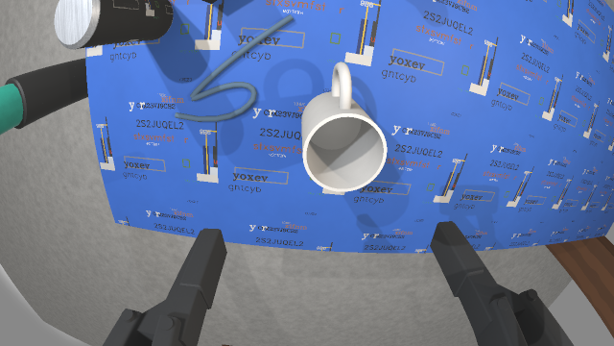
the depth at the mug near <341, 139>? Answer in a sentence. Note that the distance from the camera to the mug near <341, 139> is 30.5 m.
That 30.5 m doesn't fit this picture. I'd estimate 30.5 centimeters.

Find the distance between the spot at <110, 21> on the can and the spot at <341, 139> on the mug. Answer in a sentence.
I'd say 26.1 centimeters.

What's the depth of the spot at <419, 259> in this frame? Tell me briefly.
Looks like 173 centimeters.

